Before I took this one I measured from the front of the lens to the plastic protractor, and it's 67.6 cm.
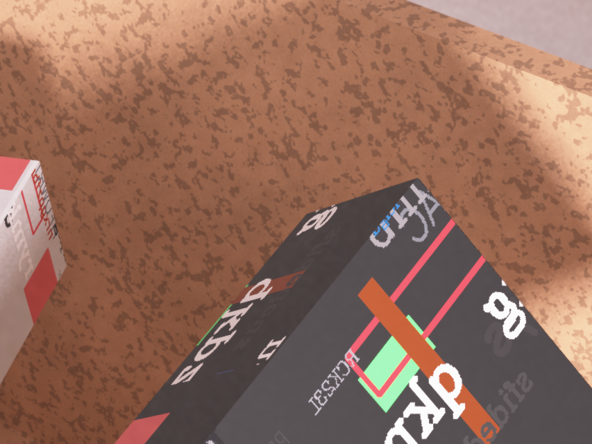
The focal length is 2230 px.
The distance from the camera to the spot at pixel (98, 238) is 69.3 cm.
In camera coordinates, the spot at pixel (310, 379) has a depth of 41.2 cm.
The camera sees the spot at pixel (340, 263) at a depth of 42.5 cm.
